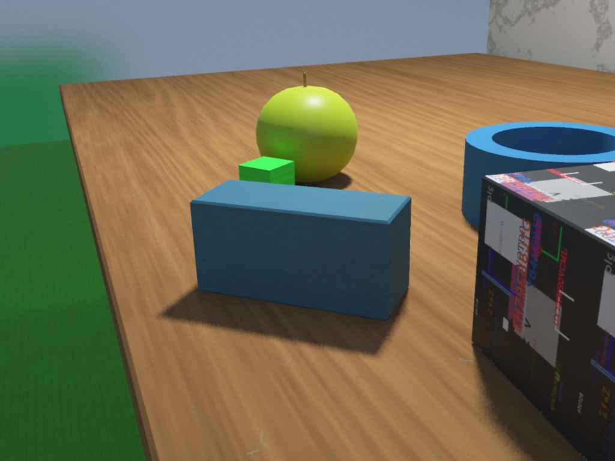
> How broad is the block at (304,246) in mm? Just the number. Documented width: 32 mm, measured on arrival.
32
